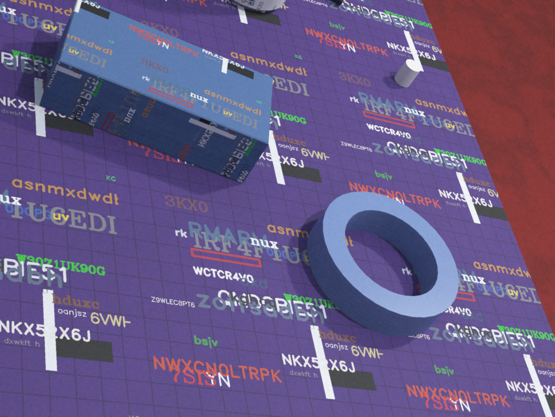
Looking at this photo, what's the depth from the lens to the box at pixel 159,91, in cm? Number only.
72.4
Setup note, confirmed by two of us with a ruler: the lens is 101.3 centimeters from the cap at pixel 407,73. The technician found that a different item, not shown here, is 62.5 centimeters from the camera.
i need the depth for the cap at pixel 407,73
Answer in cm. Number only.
101.3
